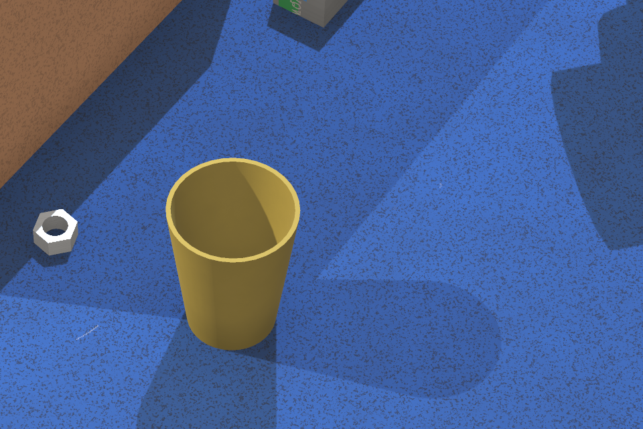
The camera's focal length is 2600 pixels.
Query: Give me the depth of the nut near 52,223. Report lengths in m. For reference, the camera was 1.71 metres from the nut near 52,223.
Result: 1.71
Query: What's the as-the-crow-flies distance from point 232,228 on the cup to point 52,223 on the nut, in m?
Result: 0.13
